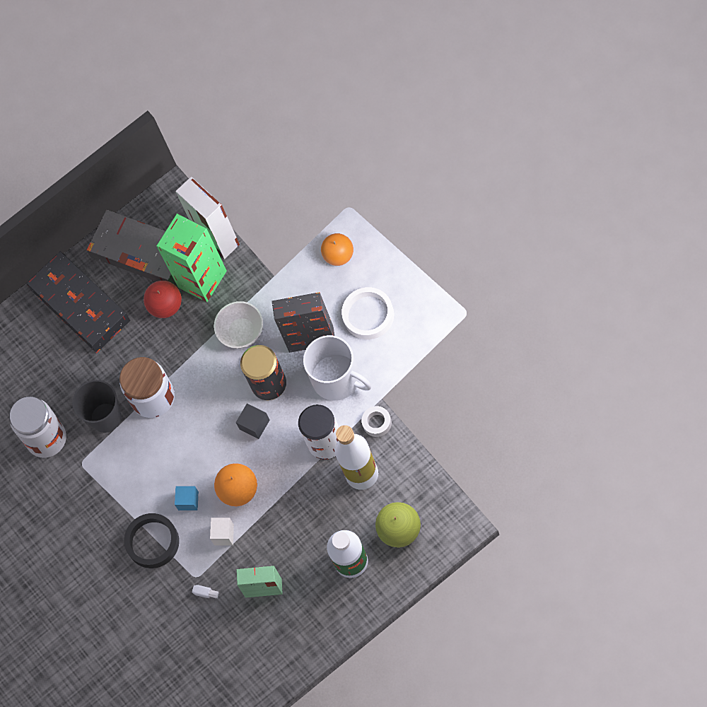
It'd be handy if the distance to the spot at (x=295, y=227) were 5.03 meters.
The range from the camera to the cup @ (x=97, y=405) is 5.02 meters.
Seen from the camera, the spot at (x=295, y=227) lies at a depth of 6.12 meters.
